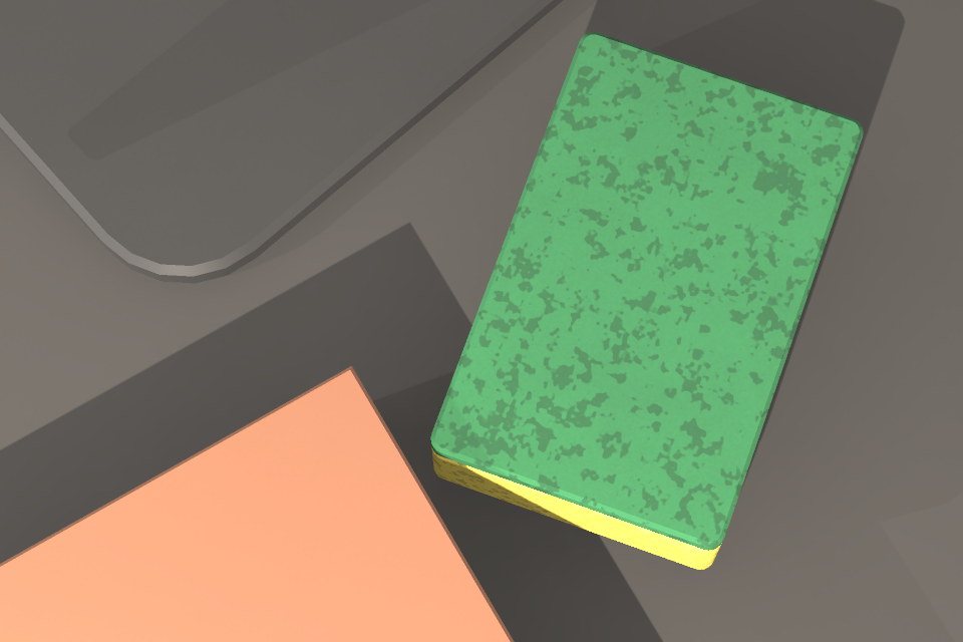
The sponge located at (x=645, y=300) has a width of 2.7 in.
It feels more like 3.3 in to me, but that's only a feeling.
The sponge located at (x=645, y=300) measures 2.7 in across.
